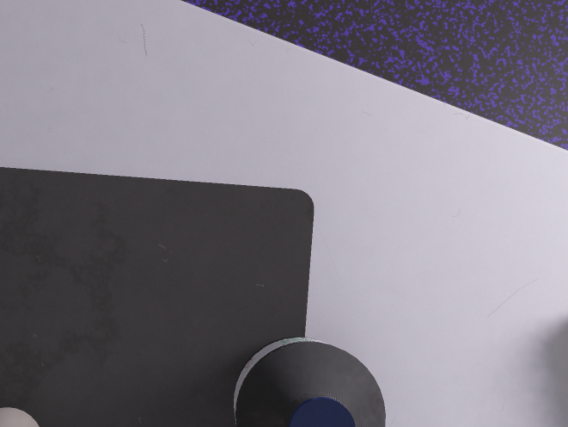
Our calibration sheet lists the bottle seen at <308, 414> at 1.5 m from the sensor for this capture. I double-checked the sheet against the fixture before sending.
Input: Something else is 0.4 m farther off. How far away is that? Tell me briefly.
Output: That comes to 1.9 m.
